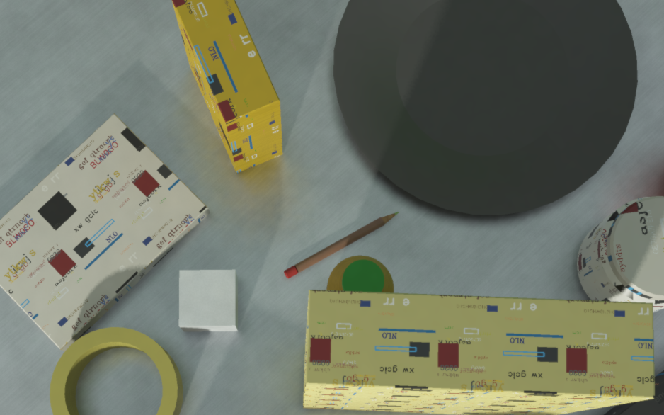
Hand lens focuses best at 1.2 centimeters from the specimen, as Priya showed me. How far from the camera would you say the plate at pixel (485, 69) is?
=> The camera is 106.1 centimeters from the plate at pixel (485, 69).
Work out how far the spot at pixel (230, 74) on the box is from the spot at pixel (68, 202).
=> Looks like 20.7 centimeters.
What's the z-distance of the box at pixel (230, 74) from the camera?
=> 88.9 centimeters.
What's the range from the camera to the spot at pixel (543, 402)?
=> Around 77.3 centimeters.
